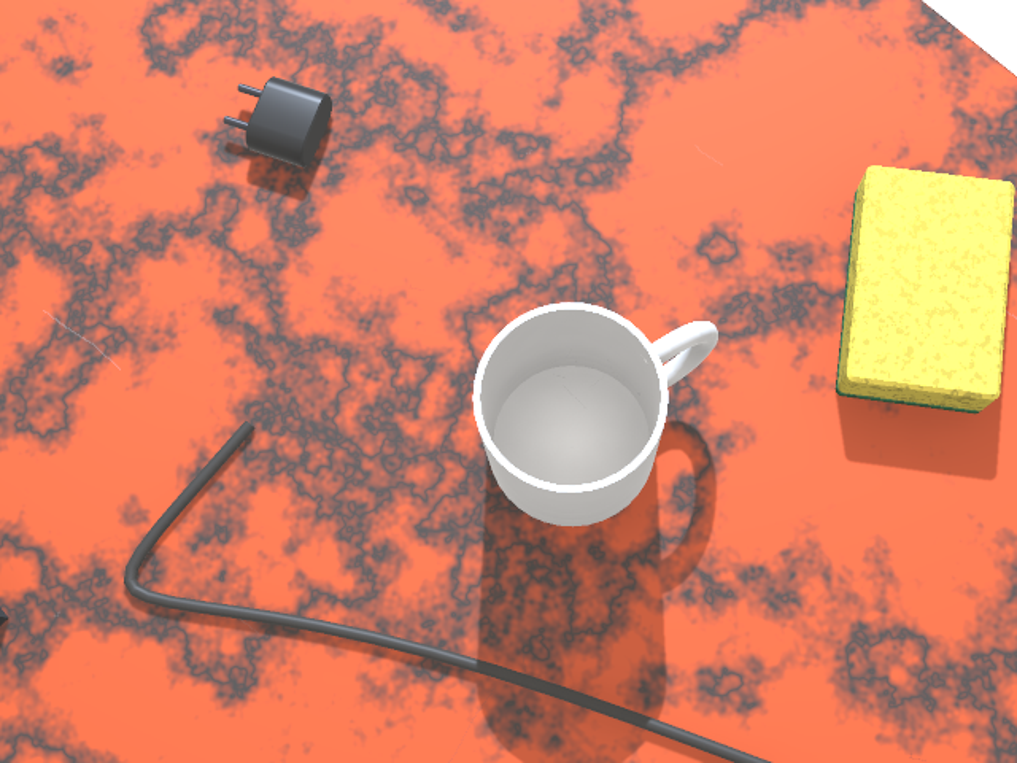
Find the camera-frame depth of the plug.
Maybe 0.727 metres.
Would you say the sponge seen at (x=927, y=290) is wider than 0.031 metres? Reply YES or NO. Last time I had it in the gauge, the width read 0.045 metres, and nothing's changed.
YES
